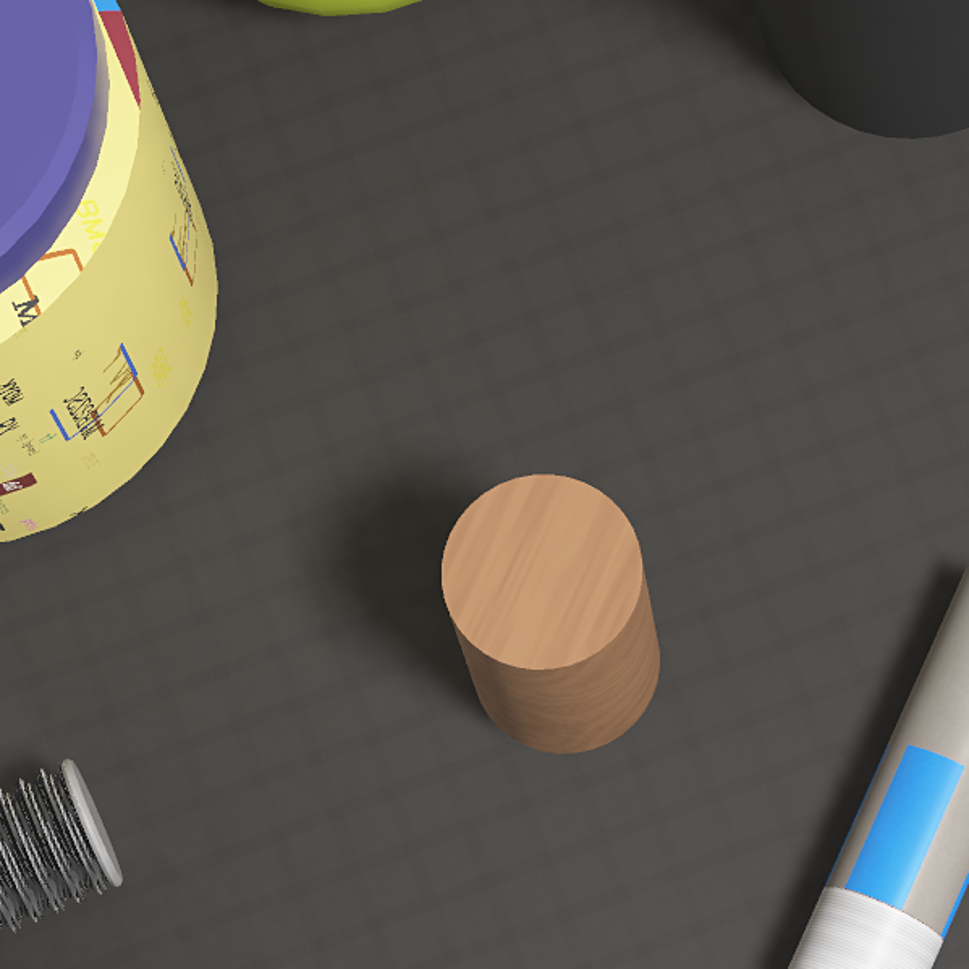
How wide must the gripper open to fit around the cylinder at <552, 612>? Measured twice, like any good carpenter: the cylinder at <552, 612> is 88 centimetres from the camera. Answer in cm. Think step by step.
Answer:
Distance = 88.0 cm (from the question)
Edge pixels: (462, 644), (646, 583)
Span in pixels = √((646 - 462)² + (644 - 583)²) = 194 px
Focal length ≈ 5110 px
Physical span = distance × span in pixels / focal length = 88.0 × 194 / 5110 = 3.3 cm
